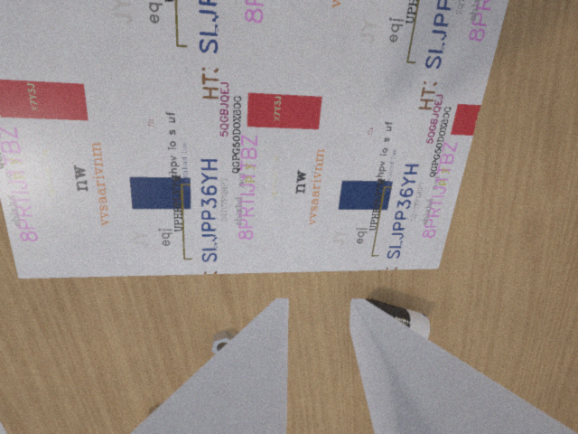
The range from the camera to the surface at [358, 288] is 12.7 inches.
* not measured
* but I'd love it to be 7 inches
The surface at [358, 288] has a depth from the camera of 12.7 inches.
